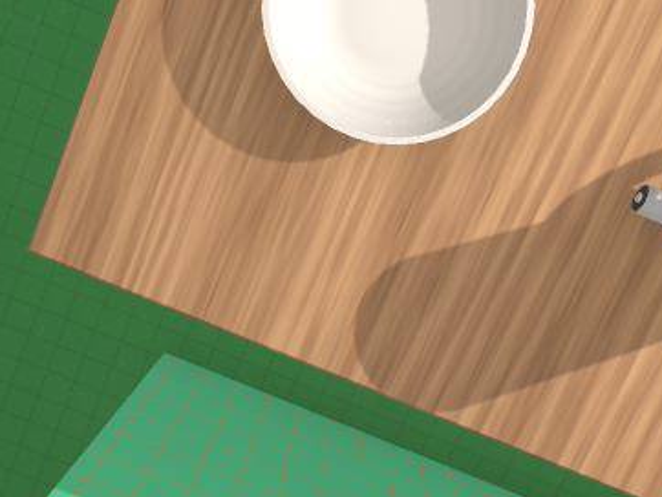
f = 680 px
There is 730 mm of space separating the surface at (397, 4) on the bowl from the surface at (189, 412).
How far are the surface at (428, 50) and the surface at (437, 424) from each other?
827 mm
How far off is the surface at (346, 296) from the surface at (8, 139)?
819 mm
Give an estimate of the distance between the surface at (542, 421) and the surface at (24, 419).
945 mm
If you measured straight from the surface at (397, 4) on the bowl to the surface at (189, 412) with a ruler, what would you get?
730 mm
